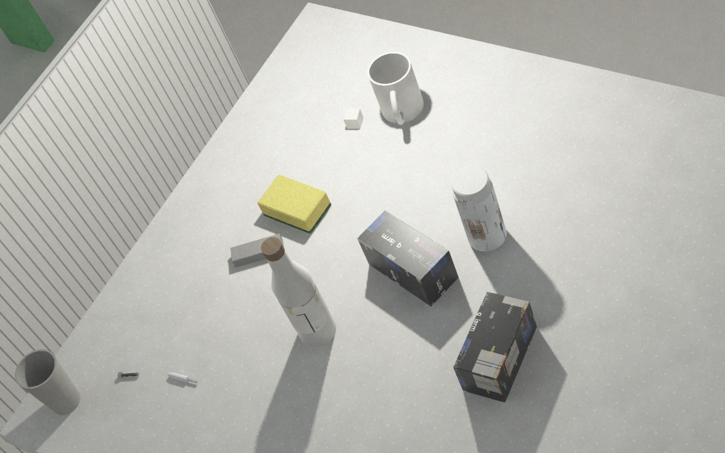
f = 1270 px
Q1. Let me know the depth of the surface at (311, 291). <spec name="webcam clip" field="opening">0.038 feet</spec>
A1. 6.1 feet from the camera.

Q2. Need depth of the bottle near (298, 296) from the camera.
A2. Roughly 6 feet.

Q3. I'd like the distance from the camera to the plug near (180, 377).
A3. Roughly 6.5 feet.

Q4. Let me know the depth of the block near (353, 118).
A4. Roughly 7.1 feet from the viewpoint.

